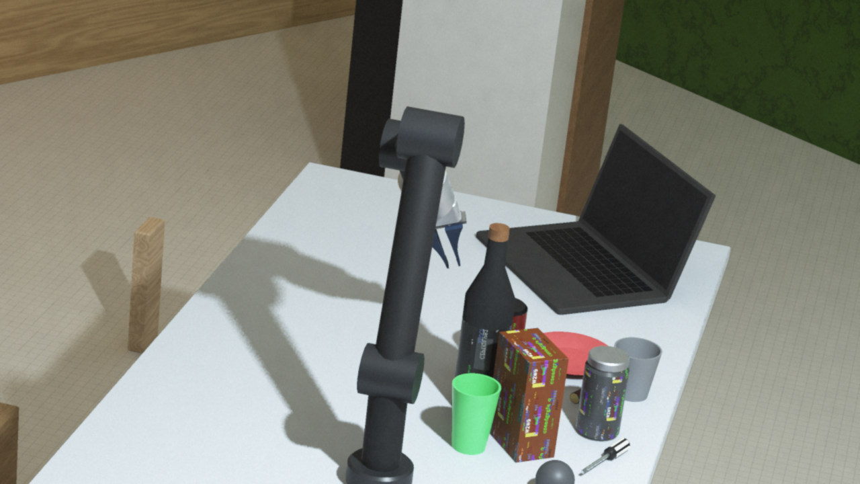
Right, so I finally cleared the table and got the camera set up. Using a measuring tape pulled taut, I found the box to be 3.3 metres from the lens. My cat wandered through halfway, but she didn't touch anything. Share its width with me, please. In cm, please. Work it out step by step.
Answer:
Distance ≈ 330.0 cm (your figure)
Edge pixels: (500, 391), (562, 400)
Apparent size = √((562 - 500)² + (400 - 391)²) = 63 px
Focal length ≈ 2240 px
True size = distance · apparent size / focal length = 330.0 · 63 / 2240 = 9.3 cm
